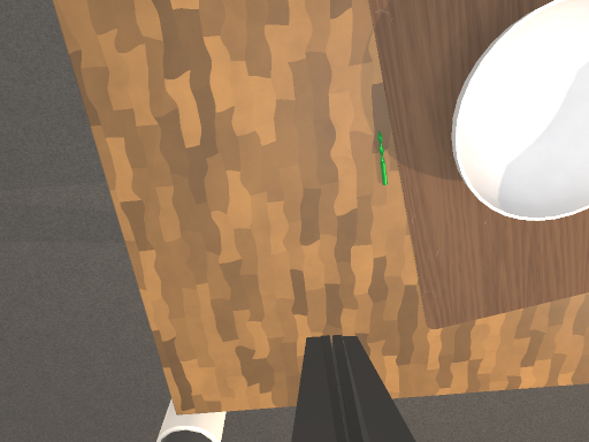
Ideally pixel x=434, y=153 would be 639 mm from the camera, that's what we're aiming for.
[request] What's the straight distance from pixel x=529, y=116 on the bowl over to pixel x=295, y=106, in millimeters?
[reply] 232 mm
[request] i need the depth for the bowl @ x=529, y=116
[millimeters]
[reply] 345 mm
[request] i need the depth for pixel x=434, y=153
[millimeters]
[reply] 361 mm
